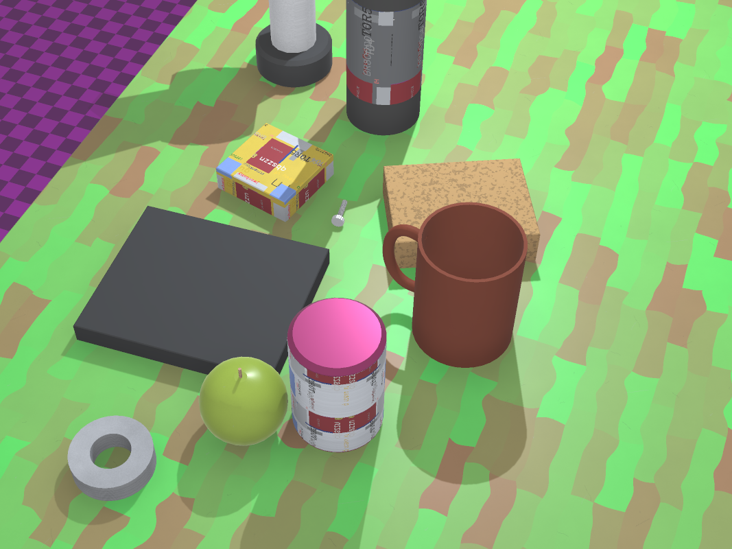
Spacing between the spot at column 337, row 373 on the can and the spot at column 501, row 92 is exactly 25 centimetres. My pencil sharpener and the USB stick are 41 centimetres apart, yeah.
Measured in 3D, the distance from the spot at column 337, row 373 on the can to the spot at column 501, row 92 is 25 centimetres.
